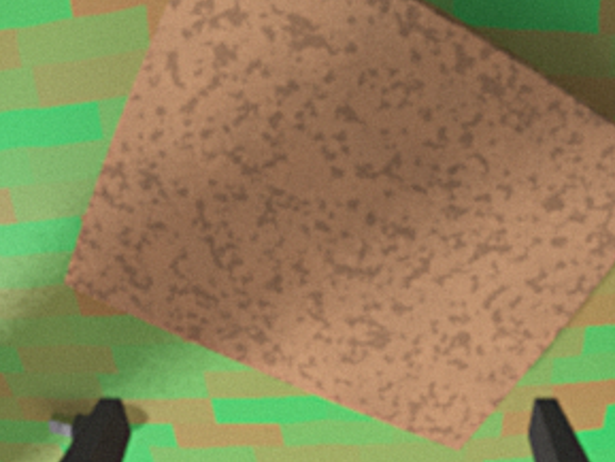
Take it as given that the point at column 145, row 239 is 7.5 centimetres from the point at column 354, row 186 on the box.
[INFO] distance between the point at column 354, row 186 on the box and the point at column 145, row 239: 7.5 centimetres
